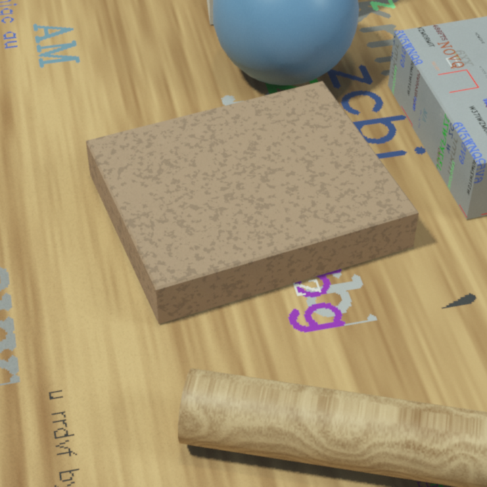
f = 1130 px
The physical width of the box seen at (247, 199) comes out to 4.2 in.
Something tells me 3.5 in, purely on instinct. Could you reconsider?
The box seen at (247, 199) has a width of 4.2 in.
